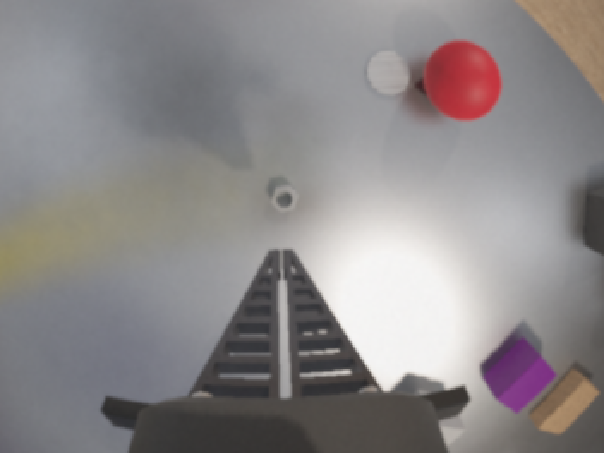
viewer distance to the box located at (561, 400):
22.8 centimeters
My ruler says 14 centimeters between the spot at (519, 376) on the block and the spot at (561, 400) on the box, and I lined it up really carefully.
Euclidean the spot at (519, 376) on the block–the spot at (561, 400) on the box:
14 centimeters
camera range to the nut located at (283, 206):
17.6 centimeters
